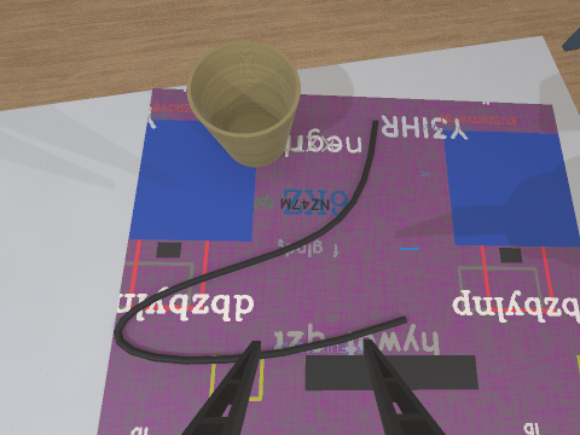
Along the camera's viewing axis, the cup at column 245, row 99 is 32.4 centimetres out.
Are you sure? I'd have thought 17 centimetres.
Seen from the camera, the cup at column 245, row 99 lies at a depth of 32.4 centimetres.
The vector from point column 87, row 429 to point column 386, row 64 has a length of 42.2 centimetres.
